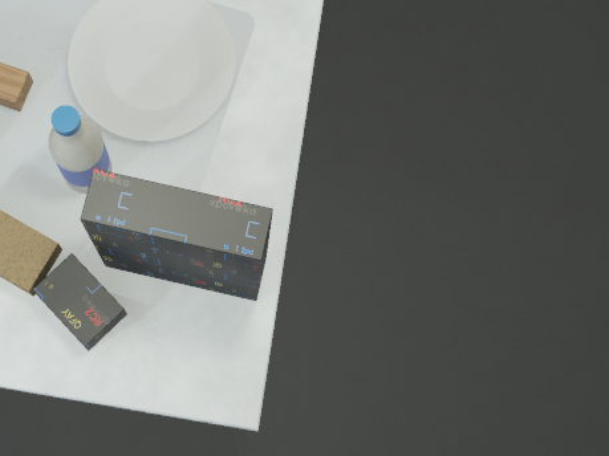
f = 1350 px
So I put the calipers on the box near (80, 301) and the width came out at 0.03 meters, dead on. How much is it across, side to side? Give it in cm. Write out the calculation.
True size = 3.0 cm (your figure)
Answer: 3.0 cm
